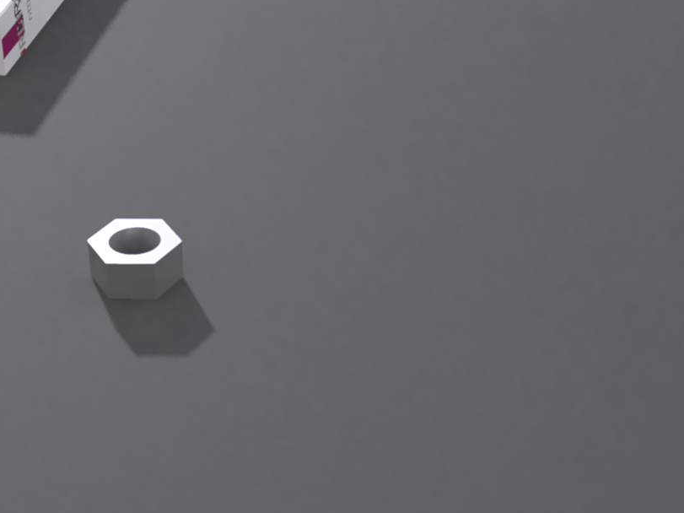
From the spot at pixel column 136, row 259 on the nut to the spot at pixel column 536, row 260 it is 12.9 cm.
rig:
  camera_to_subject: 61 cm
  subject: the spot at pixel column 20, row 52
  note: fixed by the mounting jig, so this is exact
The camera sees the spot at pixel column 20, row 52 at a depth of 61 cm.
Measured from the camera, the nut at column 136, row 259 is 46.2 cm away.
